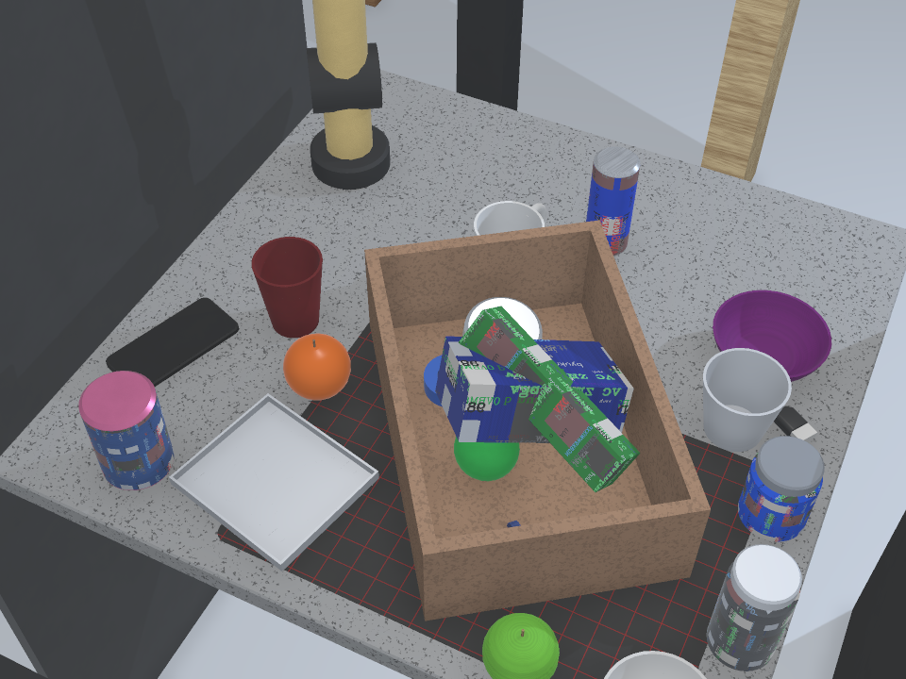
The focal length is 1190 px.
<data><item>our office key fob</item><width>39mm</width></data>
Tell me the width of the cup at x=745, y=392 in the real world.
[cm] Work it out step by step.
Depth ≈ 120.9 cm
Edge pixels: (703, 399), (787, 399)
Apparent size = 787 − 703 = 84 px
Real size = depth × apparent size ÷ focal length = 120.9 × 84 ÷ 1190 = 8.5 cm
